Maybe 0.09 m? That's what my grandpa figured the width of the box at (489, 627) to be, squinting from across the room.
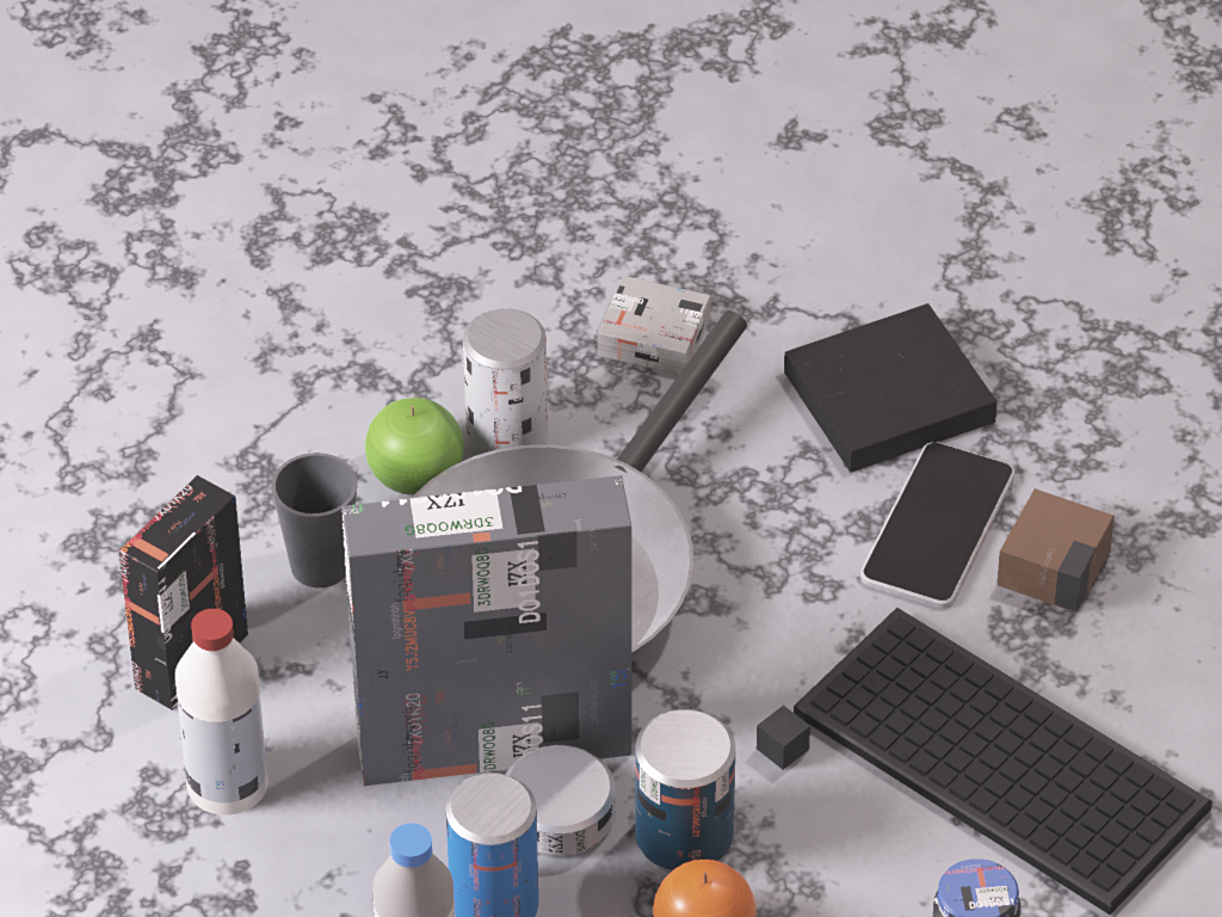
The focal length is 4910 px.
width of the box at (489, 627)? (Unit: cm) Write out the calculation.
Depth ≈ 362.1 cm
Edges: (350, 646), (632, 615)
Size in the image = √((632 - 350)² + (646 - 615)²) = 284 px
True size = depth × size in the image / focal length = 362.1 × 284 / 4910 = 20.9 cm
